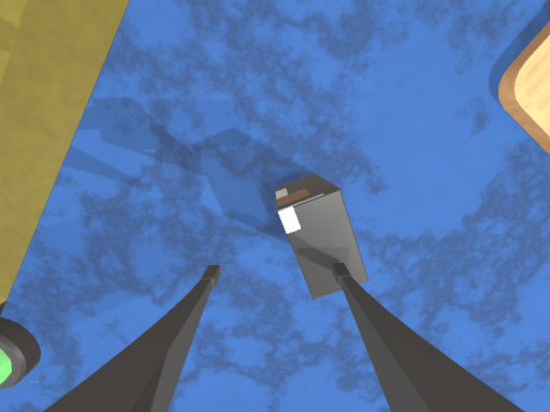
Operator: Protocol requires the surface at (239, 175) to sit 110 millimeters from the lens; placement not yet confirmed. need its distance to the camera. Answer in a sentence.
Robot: Along the camera's viewing axis, the surface at (239, 175) is 223 millimeters out.
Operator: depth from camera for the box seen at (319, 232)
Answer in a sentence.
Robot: The distance between the lens and the box seen at (319, 232) is 148 millimeters.
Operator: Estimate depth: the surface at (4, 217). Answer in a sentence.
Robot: The distance between the lens and the surface at (4, 217) is 910 millimeters.
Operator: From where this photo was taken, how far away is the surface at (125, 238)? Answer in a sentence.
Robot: The camera is separated from the surface at (125, 238) by 238 millimeters.
